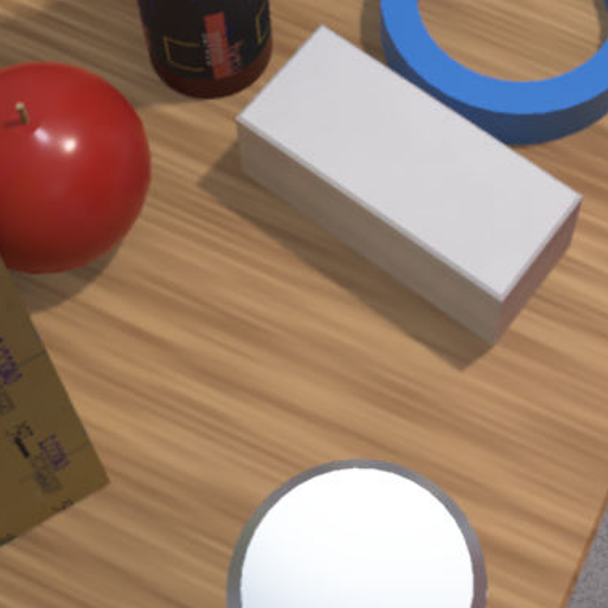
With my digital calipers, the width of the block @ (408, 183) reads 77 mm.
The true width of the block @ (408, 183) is 77 mm.
